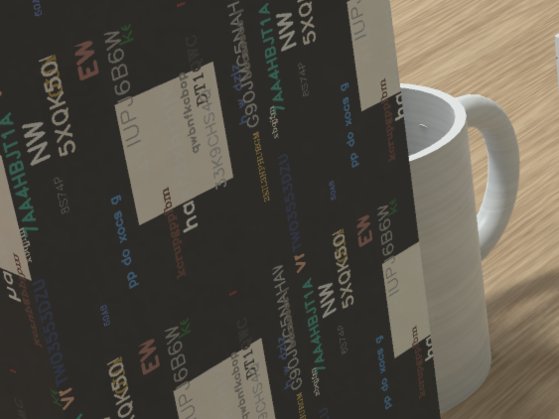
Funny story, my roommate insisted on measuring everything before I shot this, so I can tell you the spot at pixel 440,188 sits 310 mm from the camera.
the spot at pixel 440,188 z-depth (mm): 310
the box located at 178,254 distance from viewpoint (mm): 212
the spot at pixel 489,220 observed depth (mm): 361
